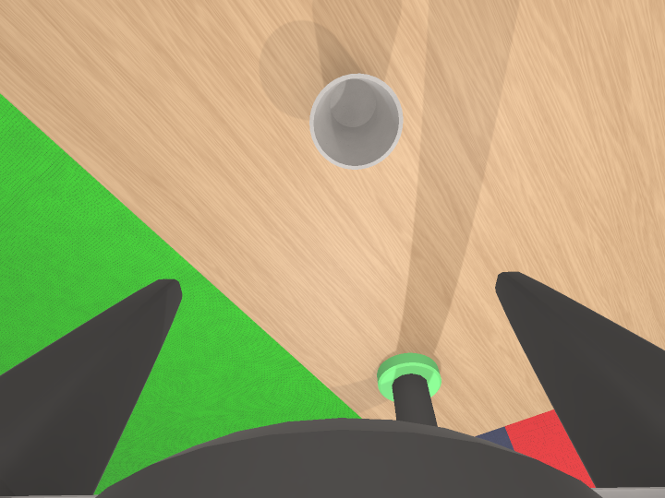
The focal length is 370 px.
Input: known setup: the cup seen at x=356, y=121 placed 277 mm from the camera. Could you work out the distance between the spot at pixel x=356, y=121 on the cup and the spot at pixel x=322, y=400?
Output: Roughly 1397 mm.
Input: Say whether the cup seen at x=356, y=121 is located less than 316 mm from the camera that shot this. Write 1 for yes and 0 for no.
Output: 1
